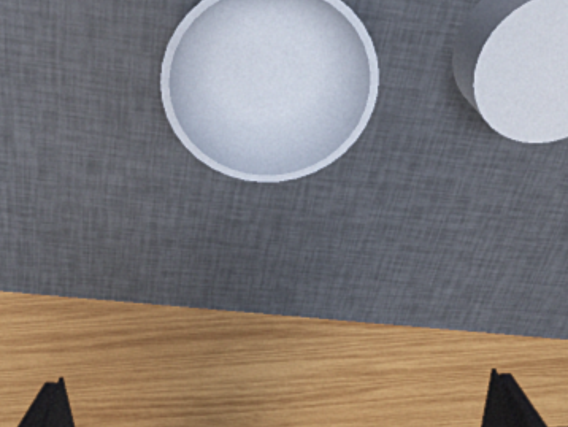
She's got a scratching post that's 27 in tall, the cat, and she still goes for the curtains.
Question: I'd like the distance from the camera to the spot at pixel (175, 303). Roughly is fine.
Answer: Around 12 in.

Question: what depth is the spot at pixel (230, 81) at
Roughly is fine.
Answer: Around 10 in.

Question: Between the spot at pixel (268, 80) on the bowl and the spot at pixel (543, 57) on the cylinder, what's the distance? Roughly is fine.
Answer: Around 4 in.

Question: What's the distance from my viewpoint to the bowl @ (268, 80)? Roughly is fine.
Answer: Around 10 in.

